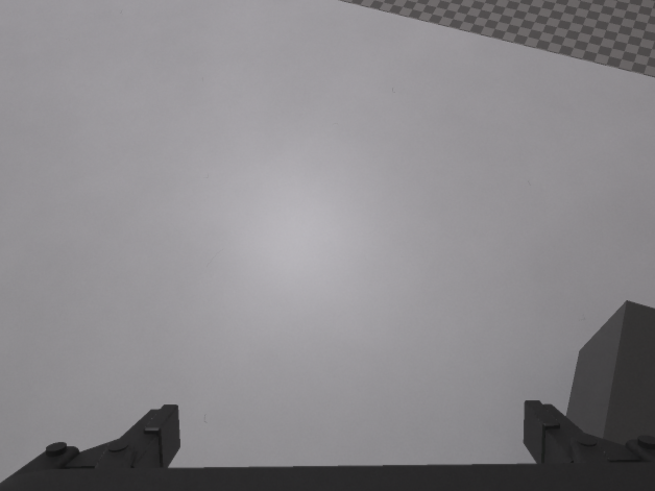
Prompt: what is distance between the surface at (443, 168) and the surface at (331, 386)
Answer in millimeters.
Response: 134 mm

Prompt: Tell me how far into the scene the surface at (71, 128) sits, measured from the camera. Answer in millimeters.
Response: 350 mm

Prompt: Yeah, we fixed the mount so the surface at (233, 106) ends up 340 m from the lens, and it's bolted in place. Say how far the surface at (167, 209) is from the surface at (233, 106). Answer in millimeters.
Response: 79 mm

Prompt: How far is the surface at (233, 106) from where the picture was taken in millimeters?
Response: 340 m can't be right. It looks like about 341 mm.

